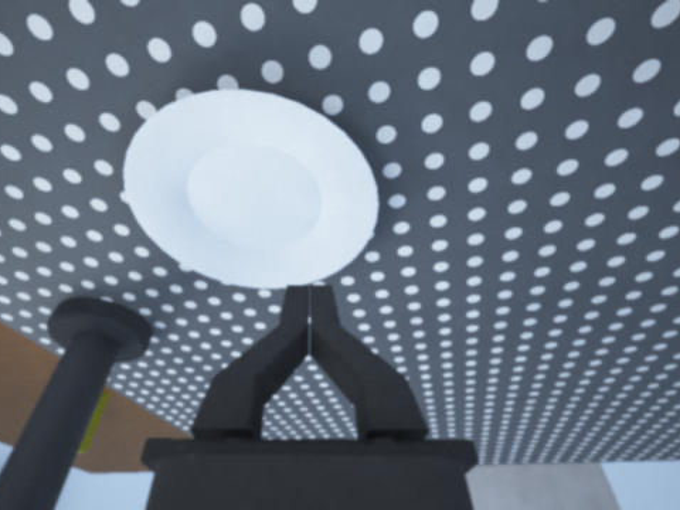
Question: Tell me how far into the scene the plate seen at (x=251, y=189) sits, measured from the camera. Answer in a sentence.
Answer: The plate seen at (x=251, y=189) is at a depth of 22.2cm.

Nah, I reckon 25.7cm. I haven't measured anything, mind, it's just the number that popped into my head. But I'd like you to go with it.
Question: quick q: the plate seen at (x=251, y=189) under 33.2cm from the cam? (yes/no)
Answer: yes

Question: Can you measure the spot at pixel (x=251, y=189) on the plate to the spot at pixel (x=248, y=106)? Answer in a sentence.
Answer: The direct distance between the spot at pixel (x=251, y=189) on the plate and the spot at pixel (x=248, y=106) works out to 5.8cm.

